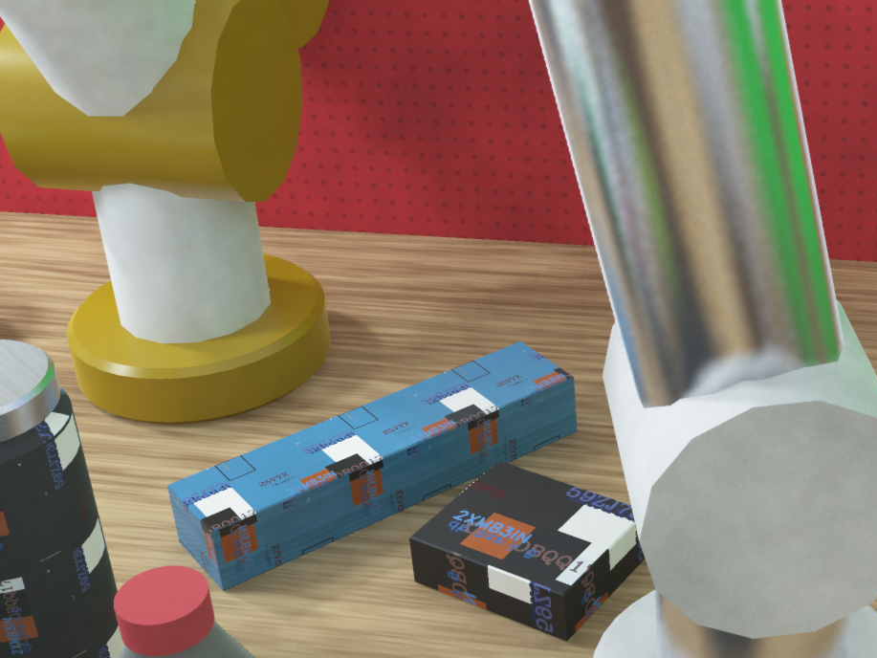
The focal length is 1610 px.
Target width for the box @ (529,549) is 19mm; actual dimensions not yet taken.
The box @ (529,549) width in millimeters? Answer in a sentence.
The width of the box @ (529,549) is 90mm.
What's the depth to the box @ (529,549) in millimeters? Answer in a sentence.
The depth of the box @ (529,549) is 716mm.
